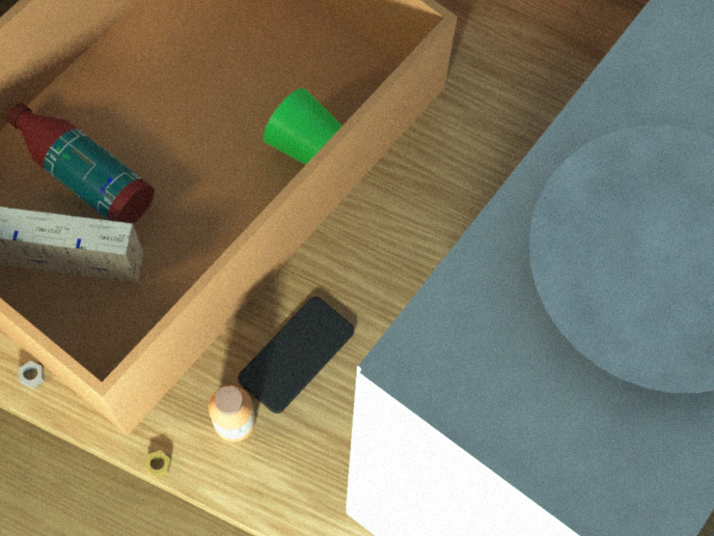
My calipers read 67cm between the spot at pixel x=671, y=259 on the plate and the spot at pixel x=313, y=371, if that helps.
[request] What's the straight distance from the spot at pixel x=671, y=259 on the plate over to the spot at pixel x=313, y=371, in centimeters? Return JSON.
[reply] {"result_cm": 67}
